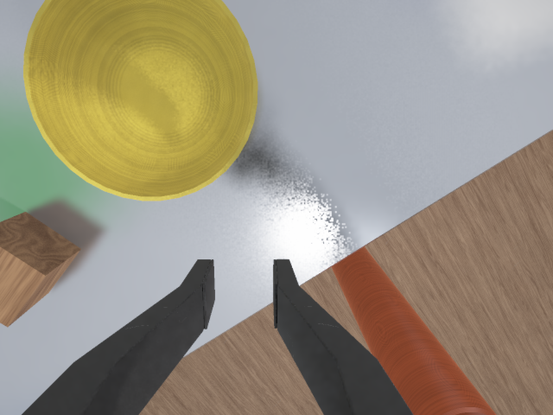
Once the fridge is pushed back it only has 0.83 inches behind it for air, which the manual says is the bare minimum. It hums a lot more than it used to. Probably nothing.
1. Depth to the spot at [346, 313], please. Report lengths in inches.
Depth: 51.8 inches.
